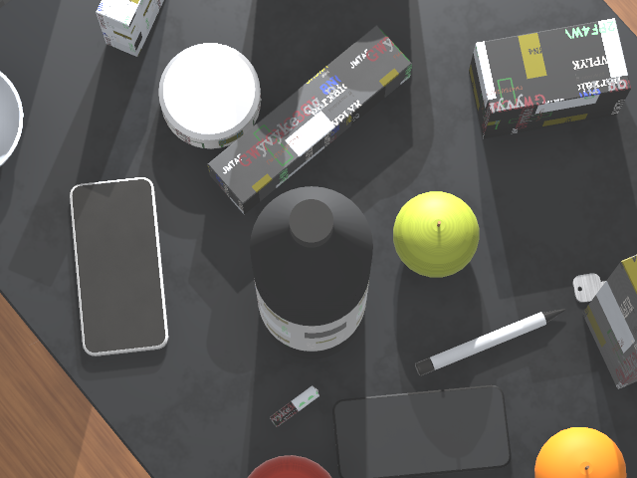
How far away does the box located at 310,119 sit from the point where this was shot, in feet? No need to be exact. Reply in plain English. Depth: 5 feet.
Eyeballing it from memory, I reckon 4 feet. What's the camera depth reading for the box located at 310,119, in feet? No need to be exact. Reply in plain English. The camera is 5 feet from the box located at 310,119.
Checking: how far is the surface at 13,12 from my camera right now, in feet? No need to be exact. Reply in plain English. Its depth is about 5 feet.
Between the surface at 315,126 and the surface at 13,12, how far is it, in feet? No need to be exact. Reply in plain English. Around 1 foot.
